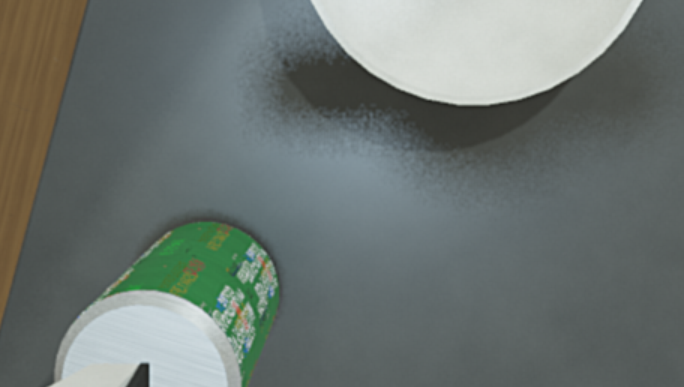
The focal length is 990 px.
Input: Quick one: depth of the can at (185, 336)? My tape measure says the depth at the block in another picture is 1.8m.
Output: ~0.341m
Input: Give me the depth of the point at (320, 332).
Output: ~0.466m
